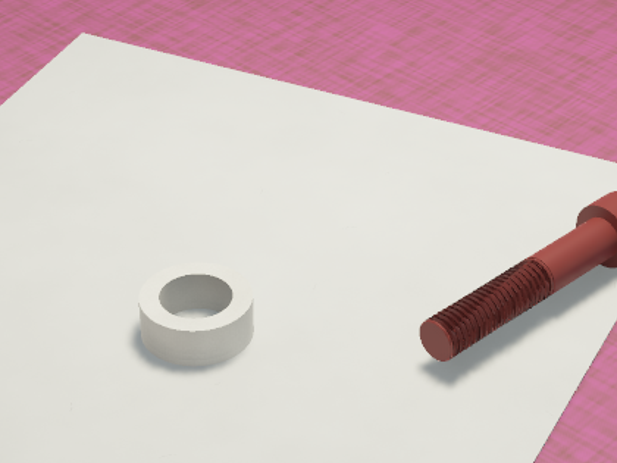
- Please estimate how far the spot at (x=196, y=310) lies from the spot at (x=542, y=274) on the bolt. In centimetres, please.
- around 15.3 cm
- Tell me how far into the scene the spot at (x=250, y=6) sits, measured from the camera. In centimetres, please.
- around 117.2 cm
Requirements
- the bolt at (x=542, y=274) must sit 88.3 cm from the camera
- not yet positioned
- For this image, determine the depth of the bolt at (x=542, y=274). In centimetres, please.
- around 92.8 cm
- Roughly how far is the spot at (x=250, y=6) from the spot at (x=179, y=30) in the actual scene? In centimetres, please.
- around 4.5 cm
